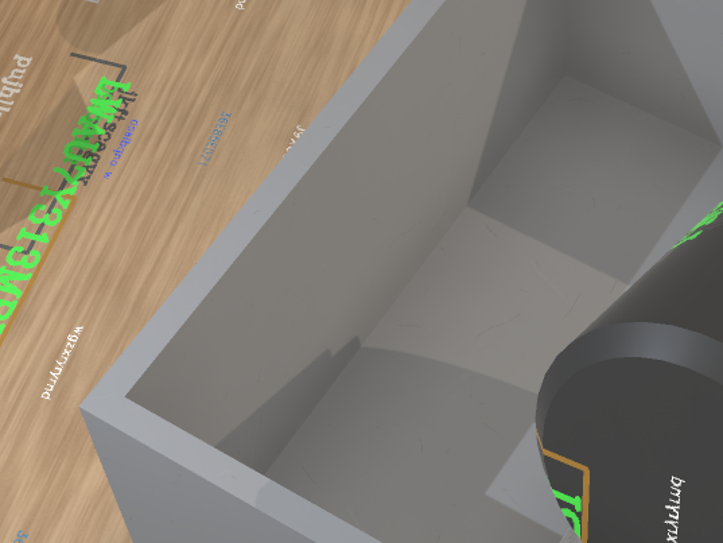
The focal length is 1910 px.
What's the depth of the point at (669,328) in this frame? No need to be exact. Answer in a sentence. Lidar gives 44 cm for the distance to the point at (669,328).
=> The camera is separated from the point at (669,328) by 44 cm.
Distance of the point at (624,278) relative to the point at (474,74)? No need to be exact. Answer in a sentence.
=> In the real scene, the point at (474,74) and the point at (624,278) are separated by 9 cm, point to point.
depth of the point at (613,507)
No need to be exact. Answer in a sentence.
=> The camera sees the point at (613,507) at a depth of 47 cm.
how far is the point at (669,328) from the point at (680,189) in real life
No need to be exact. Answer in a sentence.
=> Going straight from the point at (680,189) to the point at (669,328) covers 25 cm.
